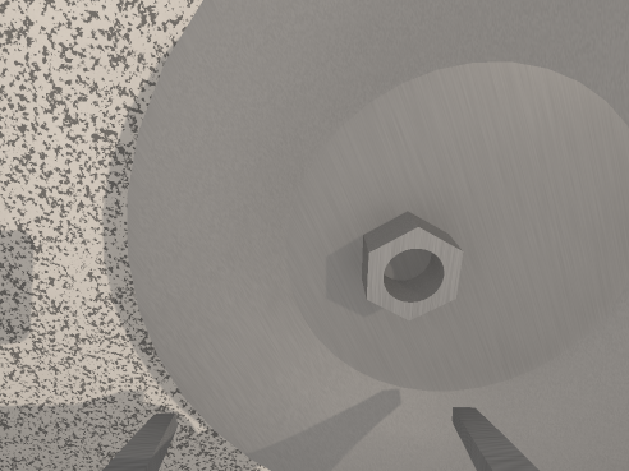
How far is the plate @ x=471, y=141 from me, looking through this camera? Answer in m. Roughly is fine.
0.12 m
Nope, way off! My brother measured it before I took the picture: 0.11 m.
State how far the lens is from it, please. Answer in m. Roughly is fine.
0.11 m
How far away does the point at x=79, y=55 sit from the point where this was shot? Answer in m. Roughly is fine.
0.1 m
